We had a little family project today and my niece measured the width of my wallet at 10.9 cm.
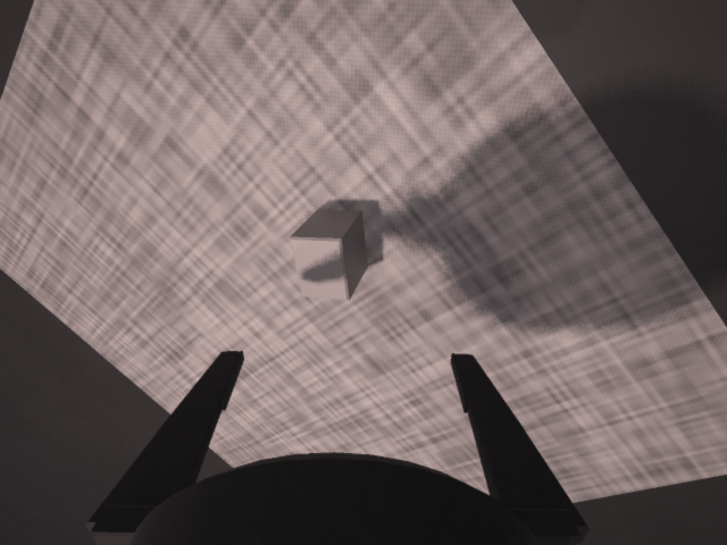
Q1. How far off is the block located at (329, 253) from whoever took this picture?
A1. Approx. 16 cm.

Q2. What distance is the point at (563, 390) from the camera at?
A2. Approx. 20 cm.

